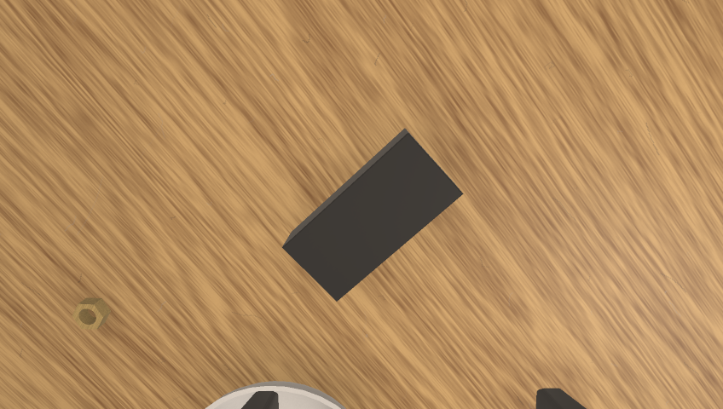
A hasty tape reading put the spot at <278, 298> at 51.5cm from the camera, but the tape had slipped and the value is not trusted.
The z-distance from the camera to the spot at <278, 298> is 27.1cm.
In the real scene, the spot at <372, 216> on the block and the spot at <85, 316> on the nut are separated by 18.6cm, point to point.
